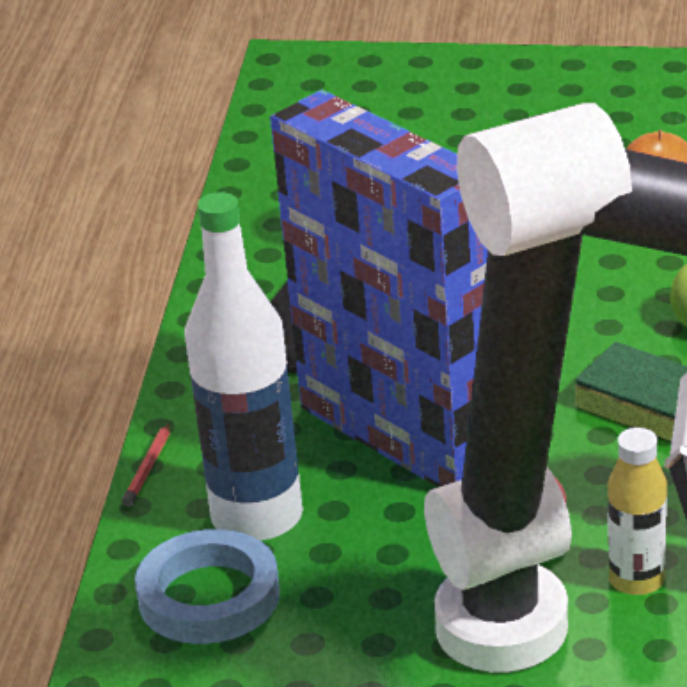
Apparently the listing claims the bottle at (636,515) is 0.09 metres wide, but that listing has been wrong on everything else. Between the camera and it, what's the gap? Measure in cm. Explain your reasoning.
Physical size ≈ 4.3 cm
Opposite edges: (609, 511), (664, 511)
Size in pixels = 664 − 609 = 55 px
Focal length ≈ 2390 px
Depth = focal length × physical size ÷ size in pixels = 2390 × 4.3 ÷ 55 = 186.9 cm
